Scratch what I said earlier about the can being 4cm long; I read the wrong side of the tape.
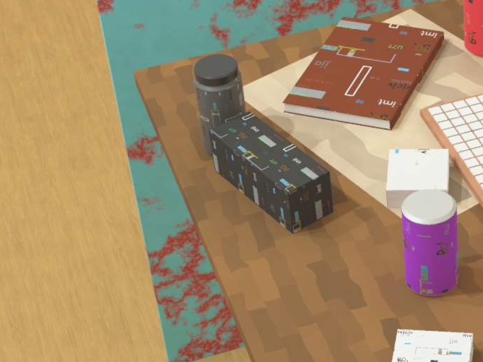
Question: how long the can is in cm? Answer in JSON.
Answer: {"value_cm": 13}

